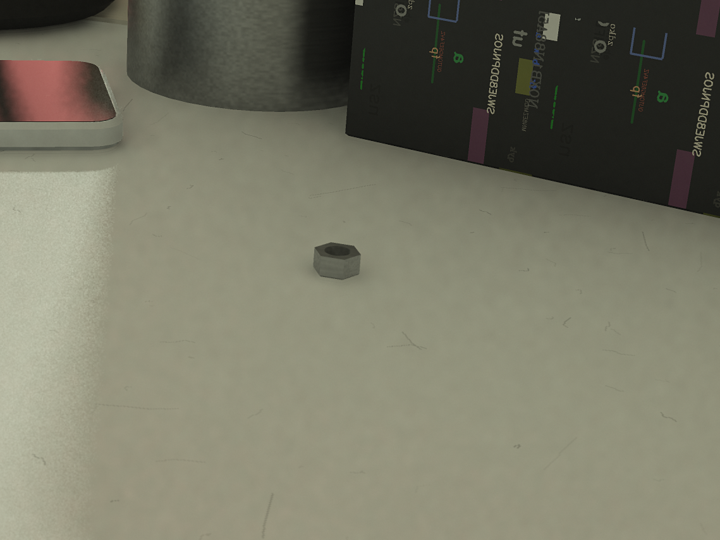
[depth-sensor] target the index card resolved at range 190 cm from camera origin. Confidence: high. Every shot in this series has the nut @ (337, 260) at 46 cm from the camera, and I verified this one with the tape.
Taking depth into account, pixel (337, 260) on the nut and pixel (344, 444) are 10.5 cm apart.
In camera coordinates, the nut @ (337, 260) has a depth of 46 cm.
